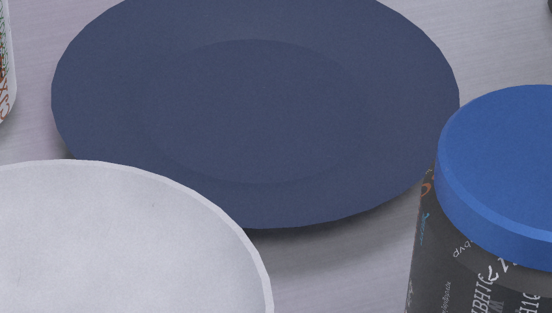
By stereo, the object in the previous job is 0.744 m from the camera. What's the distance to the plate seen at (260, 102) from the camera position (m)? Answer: ~0.641 m.
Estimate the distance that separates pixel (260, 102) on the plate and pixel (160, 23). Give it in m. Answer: ~0.068 m.
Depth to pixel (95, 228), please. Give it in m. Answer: ~0.555 m.
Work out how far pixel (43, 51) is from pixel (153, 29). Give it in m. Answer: ~0.052 m.
